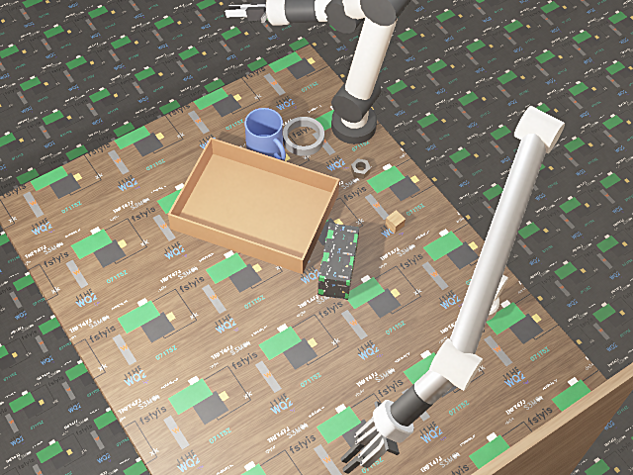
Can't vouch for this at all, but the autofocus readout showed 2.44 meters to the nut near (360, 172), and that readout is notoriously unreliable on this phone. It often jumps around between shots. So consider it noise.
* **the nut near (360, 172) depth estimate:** 2.22 meters
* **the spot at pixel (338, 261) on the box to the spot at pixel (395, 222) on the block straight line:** 0.19 meters
